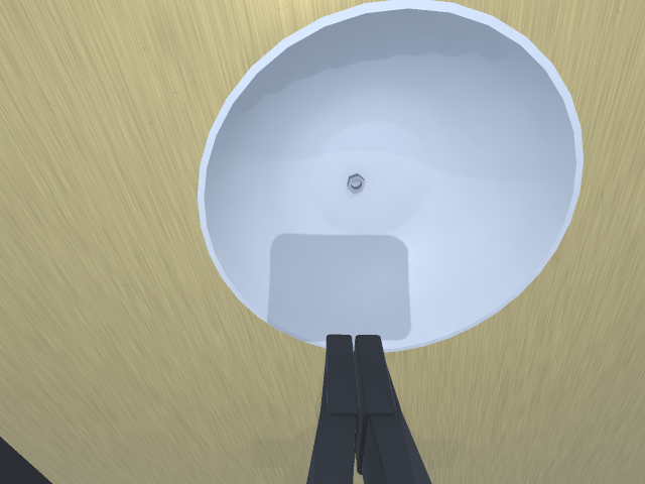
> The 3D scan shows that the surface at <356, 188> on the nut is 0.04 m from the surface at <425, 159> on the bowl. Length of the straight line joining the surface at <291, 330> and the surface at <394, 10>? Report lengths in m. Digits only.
0.146
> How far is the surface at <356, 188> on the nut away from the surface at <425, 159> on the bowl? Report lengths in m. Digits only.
0.04
